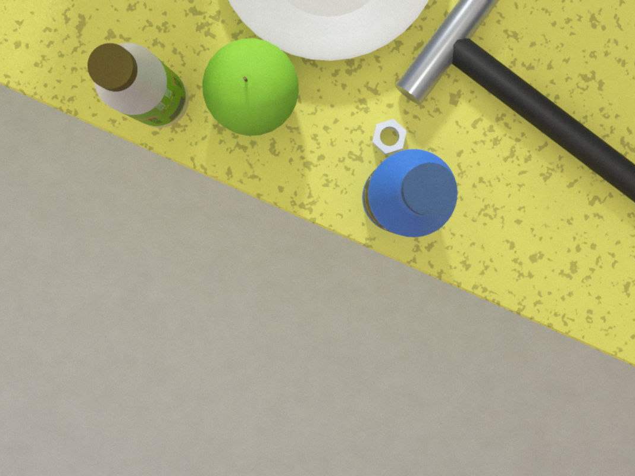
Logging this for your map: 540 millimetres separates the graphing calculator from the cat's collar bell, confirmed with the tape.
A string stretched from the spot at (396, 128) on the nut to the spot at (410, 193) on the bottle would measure 225 millimetres.
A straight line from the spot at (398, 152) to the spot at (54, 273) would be 933 millimetres long.
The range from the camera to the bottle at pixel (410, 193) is 452 millimetres.
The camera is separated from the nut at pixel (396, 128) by 668 millimetres.
